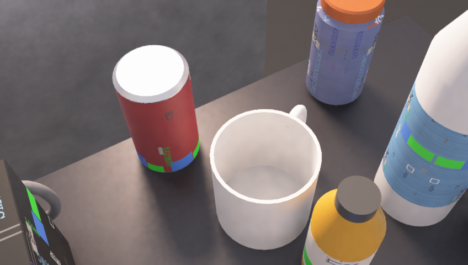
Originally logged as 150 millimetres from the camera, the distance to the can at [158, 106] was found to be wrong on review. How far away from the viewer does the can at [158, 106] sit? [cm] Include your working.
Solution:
True size ≈ 6.3 cm
Opposite edges: (125, 120), (192, 97)
Size in pixels = √((192 - 125)² + (120 - 97)²) = 71 px
Focal length ≈ 500 px
Depth = focal length × true size / size in pixels = 500 × 6.3 / 71 = 44.4 cm
